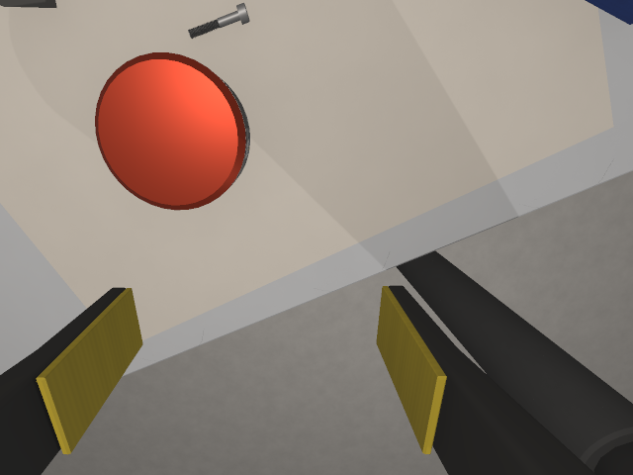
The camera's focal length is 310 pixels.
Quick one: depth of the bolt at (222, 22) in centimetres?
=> 17.1 cm.
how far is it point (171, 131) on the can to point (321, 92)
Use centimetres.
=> 9.6 cm.
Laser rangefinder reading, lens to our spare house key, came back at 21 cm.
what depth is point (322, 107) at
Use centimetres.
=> 19.9 cm.
